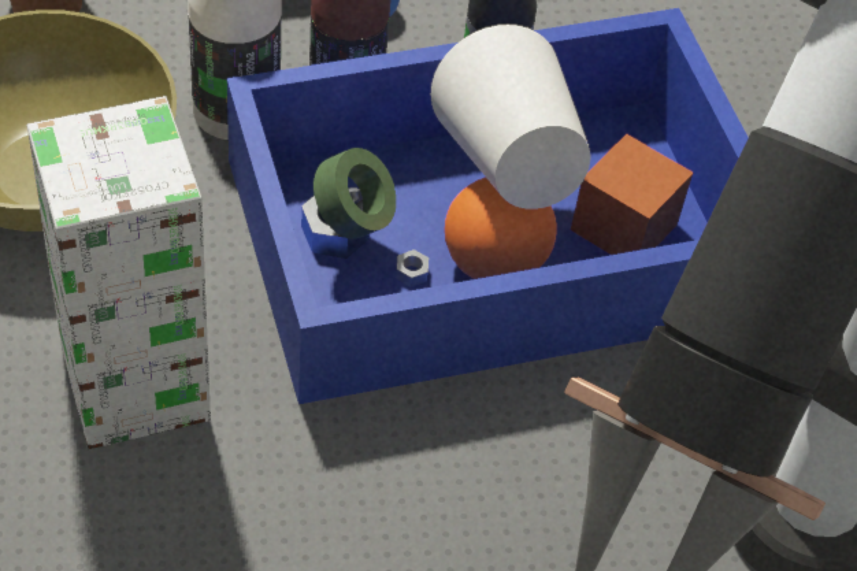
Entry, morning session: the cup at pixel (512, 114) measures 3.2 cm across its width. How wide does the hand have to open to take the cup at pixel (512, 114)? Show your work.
Physical size = 3.2 cm (given)
So the width is 3.2 cm.
